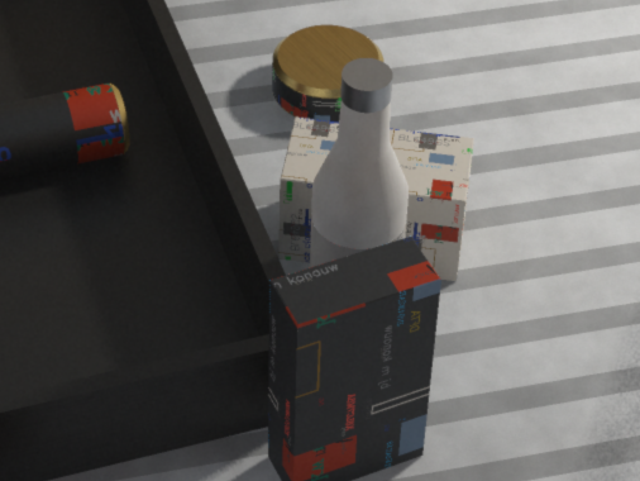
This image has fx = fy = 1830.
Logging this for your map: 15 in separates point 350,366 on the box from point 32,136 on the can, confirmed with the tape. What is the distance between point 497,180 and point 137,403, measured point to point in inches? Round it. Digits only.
15
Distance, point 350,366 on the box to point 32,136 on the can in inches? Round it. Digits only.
15
